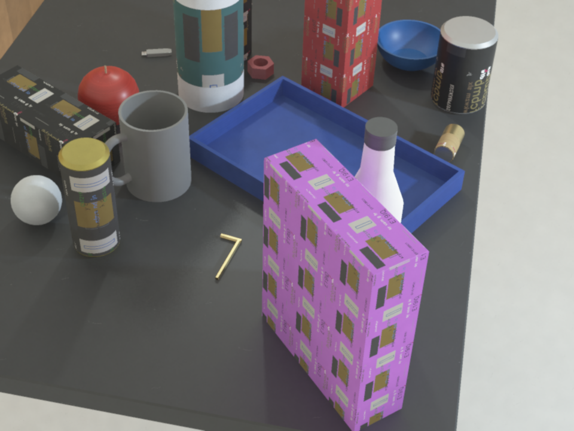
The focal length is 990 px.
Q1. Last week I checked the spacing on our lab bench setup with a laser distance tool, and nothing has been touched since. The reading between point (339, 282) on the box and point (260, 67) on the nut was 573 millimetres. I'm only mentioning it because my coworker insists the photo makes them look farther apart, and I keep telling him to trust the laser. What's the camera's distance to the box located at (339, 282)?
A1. 858 millimetres.

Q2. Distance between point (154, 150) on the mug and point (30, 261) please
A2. 185 millimetres.

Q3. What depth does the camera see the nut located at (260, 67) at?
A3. 1362 millimetres.

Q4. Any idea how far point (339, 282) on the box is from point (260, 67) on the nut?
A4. 573 millimetres.

